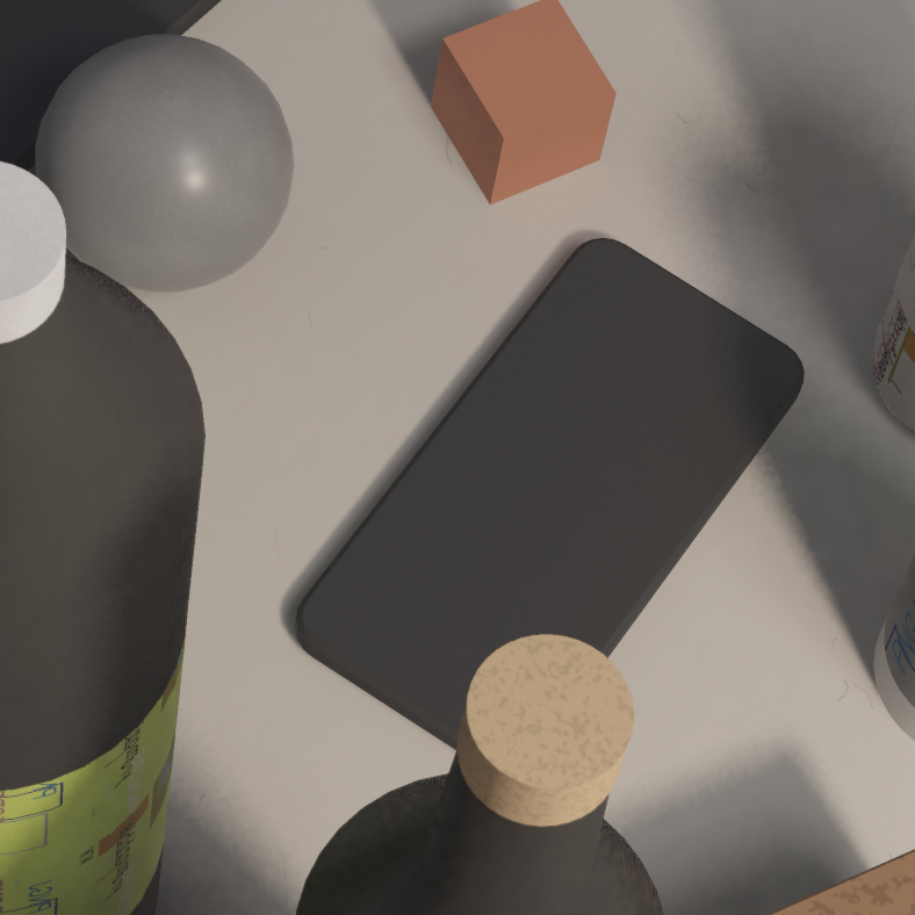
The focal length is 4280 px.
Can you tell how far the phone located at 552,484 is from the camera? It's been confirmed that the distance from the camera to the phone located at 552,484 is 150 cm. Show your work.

Distance: about 150.0 cm, as given
There's nothing to calculate: the depth is 150.0 cm.
